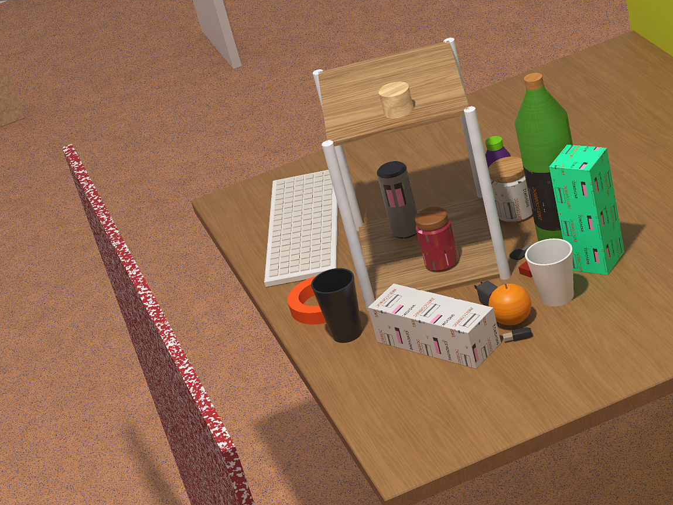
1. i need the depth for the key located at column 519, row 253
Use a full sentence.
The depth of the key located at column 519, row 253 is 2.92 m.
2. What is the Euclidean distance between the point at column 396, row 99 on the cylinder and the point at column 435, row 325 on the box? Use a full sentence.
From the point at column 396, row 99 on the cylinder to the point at column 435, row 325 on the box it is 0.36 m.
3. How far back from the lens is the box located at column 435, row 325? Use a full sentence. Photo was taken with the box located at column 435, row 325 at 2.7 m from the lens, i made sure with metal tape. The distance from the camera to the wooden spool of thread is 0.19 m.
Measured from the camera, the box located at column 435, row 325 is 2.7 m away.
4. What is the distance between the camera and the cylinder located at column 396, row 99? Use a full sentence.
Relative to the camera, the cylinder located at column 396, row 99 sits at a depth of 2.74 m.
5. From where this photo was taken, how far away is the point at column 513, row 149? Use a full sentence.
The camera depth at the point at column 513, row 149 is 3.25 m.
